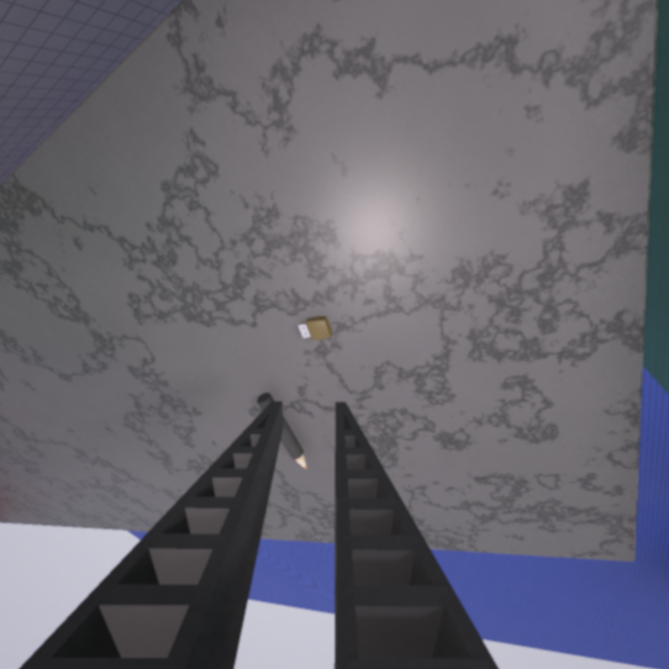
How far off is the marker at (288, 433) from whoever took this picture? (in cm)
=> 37.4 centimetres.
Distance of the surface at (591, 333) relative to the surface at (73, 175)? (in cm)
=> 43.5 centimetres.
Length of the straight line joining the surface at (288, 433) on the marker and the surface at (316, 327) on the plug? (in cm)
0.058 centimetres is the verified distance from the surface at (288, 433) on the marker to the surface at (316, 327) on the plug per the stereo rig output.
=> About 16.6 centimetres, going by the photo. Is 0.058 centimetres a typo?
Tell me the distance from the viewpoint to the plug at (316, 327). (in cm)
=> 27.7 centimetres.
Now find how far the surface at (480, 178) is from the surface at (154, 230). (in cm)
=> 26.1 centimetres.
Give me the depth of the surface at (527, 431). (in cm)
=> 30 centimetres.
